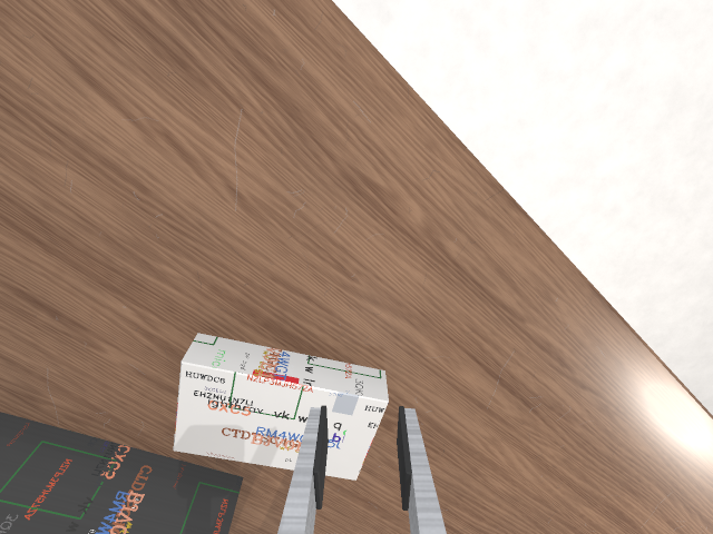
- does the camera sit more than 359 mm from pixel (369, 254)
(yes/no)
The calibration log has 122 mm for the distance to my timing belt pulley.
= No
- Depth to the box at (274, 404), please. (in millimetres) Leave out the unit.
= 243
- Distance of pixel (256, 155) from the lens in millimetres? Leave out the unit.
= 205
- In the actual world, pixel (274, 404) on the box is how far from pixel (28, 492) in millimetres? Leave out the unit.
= 170
